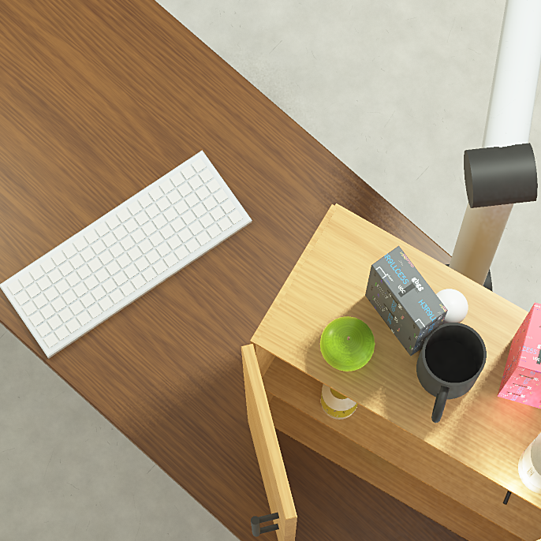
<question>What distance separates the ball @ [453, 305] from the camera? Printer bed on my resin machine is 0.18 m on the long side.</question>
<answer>The camera is 2.26 m from the ball @ [453, 305].</answer>
